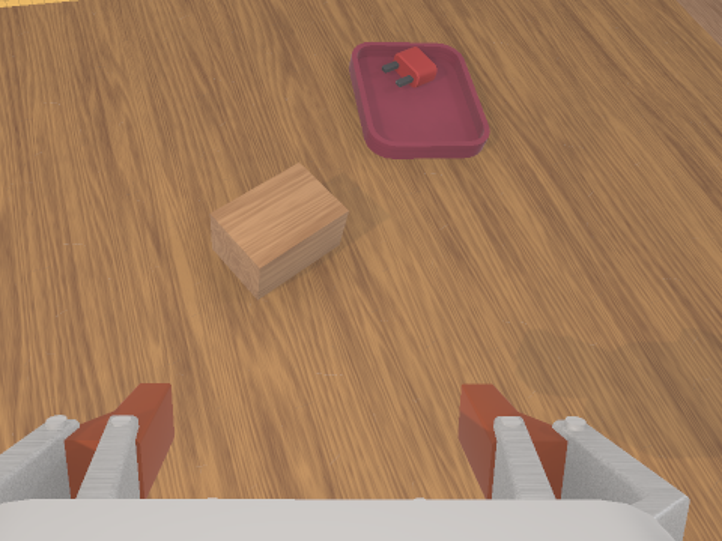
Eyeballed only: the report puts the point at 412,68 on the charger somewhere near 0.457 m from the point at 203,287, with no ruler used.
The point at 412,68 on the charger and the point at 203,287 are 0.295 m apart.
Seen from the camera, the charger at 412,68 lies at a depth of 0.559 m.
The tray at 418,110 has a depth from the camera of 0.558 m.
